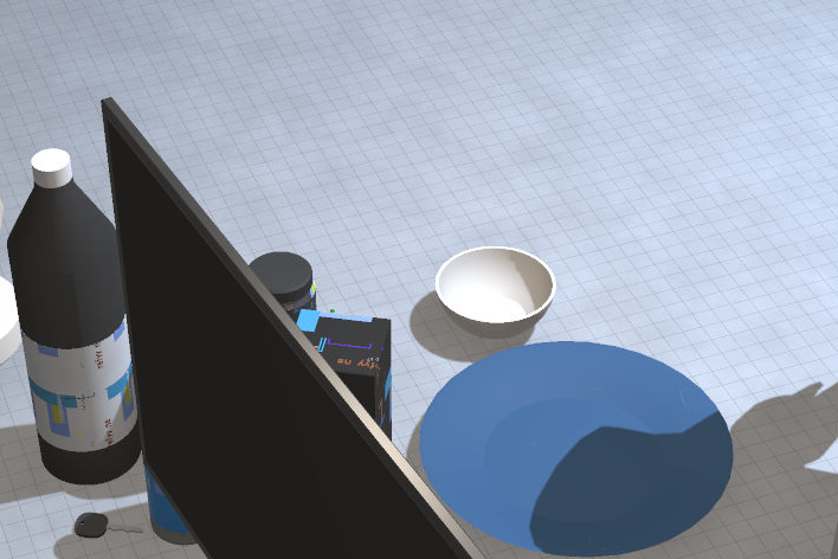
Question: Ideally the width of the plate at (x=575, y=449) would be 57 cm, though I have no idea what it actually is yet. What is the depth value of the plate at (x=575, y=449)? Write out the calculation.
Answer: True span ~ 26.5 cm
Edge pixels: (419, 441), (732, 456)
Span in pixels = sqrt((732 - 419)**2 + (456 - 441)**2) = 313 px
Focal length ~ 2110 px
Distance = focal length * true span / span in pixels = 2110 * 26.5 / 313 = 178.6 cm
